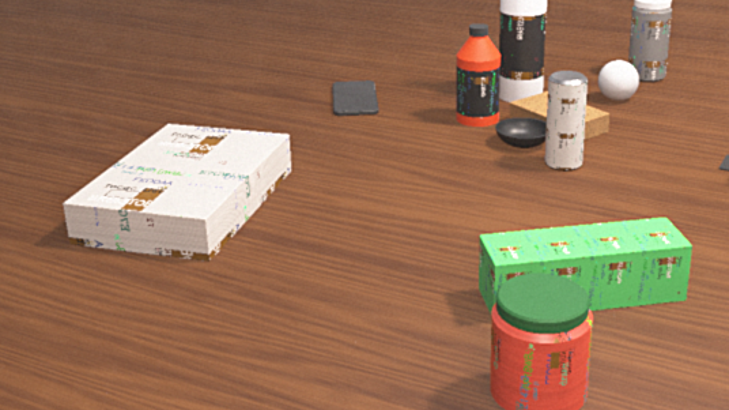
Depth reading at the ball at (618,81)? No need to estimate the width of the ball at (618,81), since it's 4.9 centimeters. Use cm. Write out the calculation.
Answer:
Physical size ≈ 4.9 cm (given)
Opposite edges: (599, 81), (638, 81)
Size in pixels = 638 - 599 = 39 px
Focal length ≈ 970 px
Depth = focal length × physical size / size in pixels = 970 × 4.9 / 39 = 121.9 cm
